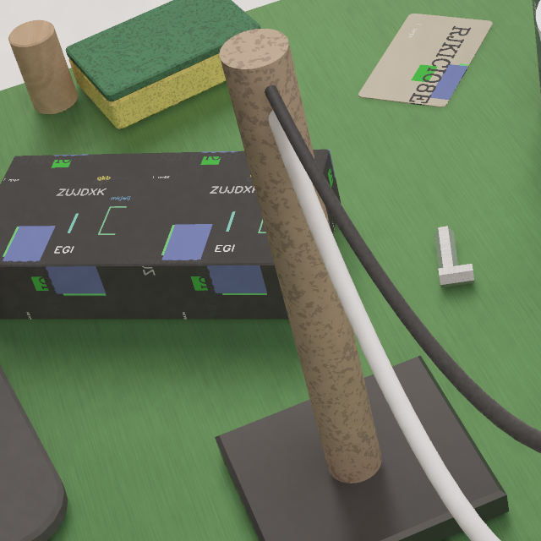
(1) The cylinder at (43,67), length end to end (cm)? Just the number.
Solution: 5.5
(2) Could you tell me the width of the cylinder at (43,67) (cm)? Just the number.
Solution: 2.7
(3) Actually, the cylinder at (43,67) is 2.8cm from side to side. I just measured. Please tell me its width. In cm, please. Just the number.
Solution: 2.8
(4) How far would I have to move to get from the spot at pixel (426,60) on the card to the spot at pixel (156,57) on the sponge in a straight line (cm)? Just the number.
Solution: 16.5
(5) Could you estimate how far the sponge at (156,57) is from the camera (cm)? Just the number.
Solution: 90.6
